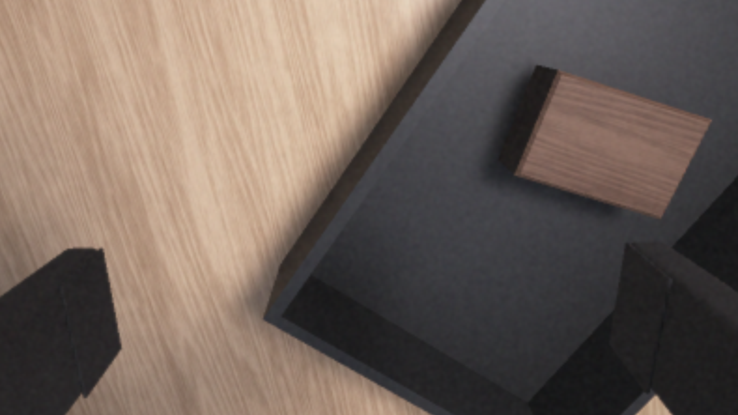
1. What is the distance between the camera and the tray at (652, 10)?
Approximately 20.9 centimeters.
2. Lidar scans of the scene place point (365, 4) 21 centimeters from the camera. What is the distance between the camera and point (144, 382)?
Approximately 27.2 centimeters.
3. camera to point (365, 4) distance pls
21 centimeters.
